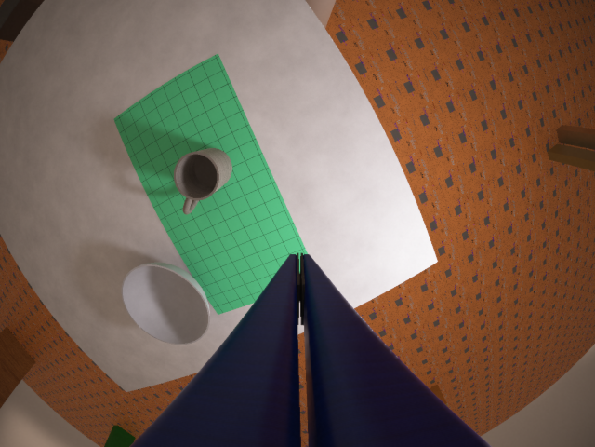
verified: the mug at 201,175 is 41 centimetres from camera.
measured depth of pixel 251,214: 44 centimetres
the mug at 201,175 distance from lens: 41 centimetres
